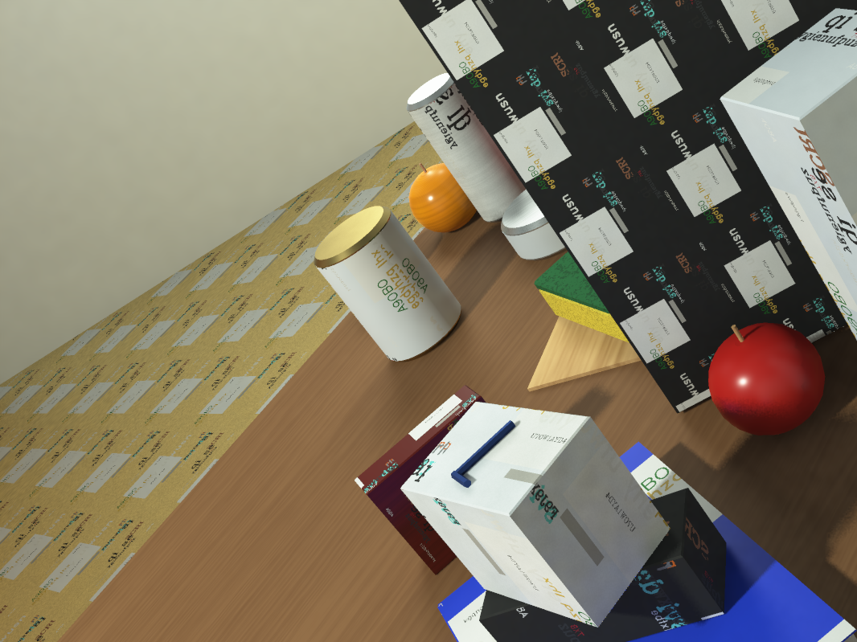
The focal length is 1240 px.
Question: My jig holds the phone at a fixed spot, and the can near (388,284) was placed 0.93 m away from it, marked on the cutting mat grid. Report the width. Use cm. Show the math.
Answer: Depth ≈ 93.0 cm (your figure)
Endpoints: (352, 312), (425, 257)
Size in the image = sqrt((425 - 352)^2 + (312 - 257)^2) = 91 px
Physical size = depth * size in the image / focal length = 93.0 * 91 / 1240 = 6.8 cm
